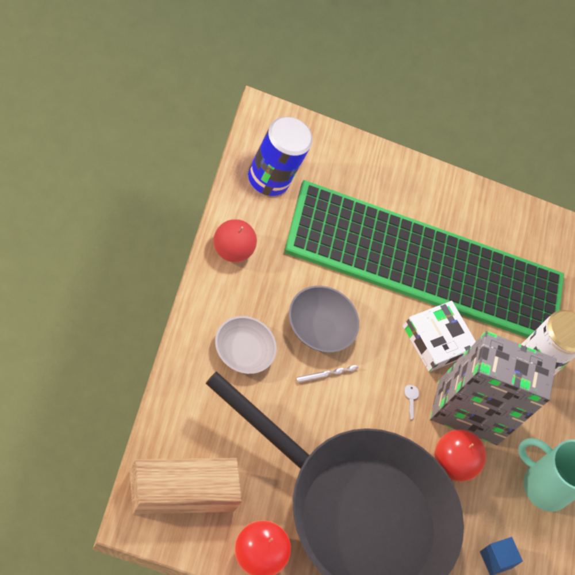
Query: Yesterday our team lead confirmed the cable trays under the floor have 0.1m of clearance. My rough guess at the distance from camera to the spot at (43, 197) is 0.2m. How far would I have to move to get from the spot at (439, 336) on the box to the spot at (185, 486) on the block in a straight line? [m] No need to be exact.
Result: 0.5
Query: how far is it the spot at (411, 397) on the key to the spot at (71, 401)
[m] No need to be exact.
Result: 0.8
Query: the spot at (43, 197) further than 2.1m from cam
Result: yes
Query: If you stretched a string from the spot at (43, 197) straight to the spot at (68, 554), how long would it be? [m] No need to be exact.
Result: 0.7
